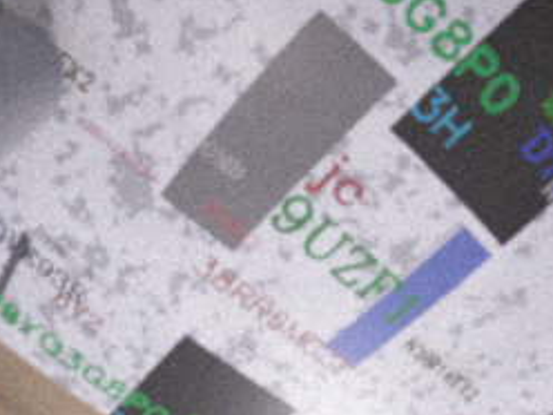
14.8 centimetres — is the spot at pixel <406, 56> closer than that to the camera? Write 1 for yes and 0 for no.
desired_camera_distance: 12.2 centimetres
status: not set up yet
0
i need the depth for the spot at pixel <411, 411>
Approximately 26.9 centimetres.
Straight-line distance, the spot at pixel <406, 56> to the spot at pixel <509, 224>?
That's roughly 9.5 centimetres.
